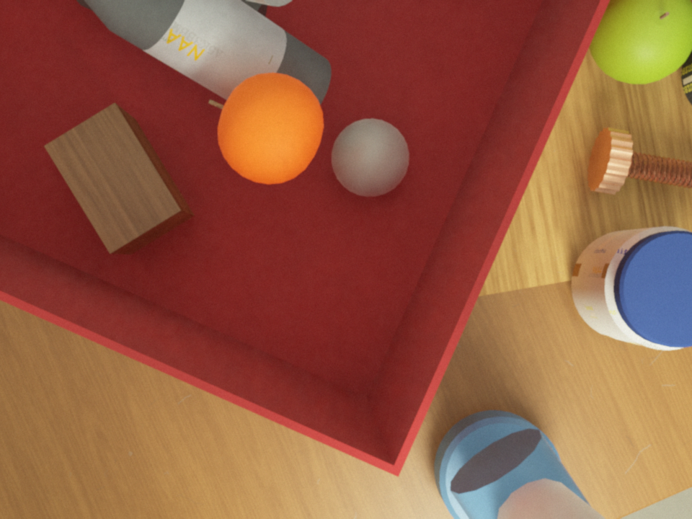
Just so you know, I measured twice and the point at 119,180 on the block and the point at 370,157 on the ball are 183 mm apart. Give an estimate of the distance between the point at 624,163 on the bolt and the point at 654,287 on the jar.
106 mm

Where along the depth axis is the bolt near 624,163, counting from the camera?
639 mm

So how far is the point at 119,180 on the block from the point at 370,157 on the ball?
183 mm

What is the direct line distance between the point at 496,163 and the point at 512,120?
37 mm

